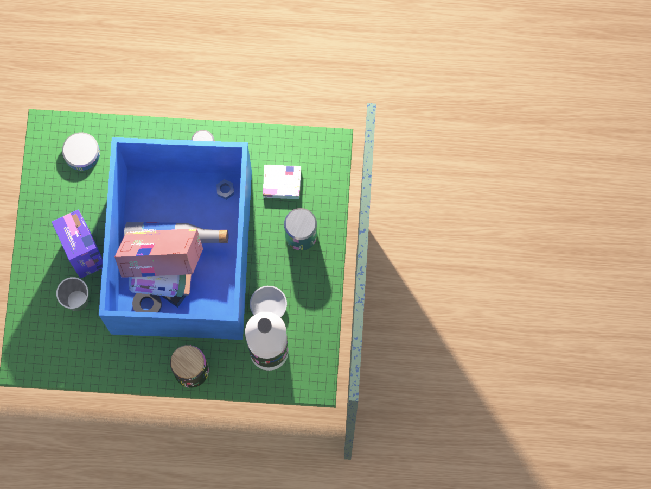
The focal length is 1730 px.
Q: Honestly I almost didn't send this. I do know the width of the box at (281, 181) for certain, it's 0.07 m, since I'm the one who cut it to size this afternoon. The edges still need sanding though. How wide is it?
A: 0.07 m
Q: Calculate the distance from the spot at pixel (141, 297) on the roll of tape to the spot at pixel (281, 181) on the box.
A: around 0.35 m
